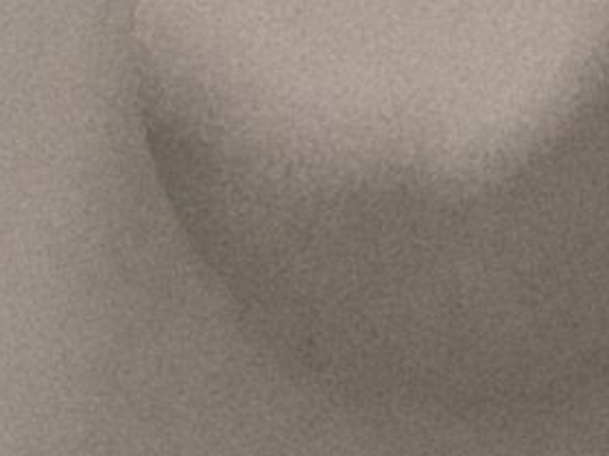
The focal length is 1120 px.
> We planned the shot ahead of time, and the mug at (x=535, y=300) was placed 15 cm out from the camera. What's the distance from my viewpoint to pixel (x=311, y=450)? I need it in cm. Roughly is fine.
12 cm from the camera.
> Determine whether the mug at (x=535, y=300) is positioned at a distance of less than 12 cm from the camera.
no
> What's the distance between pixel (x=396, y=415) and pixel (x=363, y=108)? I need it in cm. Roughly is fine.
4 cm
